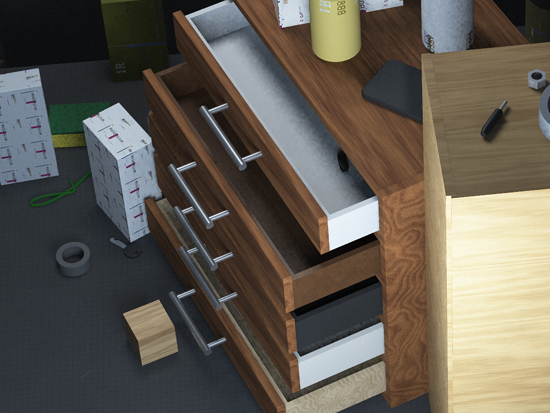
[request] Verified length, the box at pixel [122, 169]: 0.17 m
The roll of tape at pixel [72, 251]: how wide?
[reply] about 0.04 m
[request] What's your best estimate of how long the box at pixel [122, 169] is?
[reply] 0.17 m
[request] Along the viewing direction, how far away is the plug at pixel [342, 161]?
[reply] about 2.43 m
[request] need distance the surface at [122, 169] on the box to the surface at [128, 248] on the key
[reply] about 0.13 m
